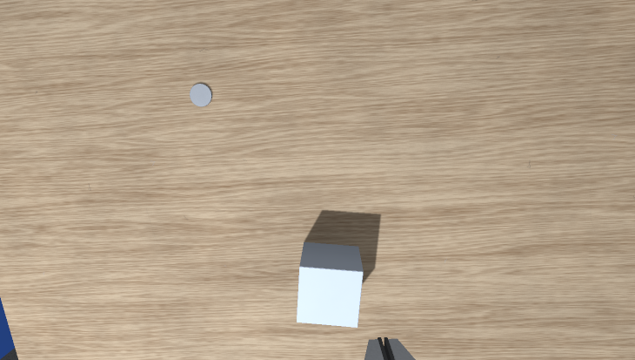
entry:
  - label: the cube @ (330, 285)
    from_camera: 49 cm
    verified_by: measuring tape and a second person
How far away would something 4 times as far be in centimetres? That would be 196 centimeters.
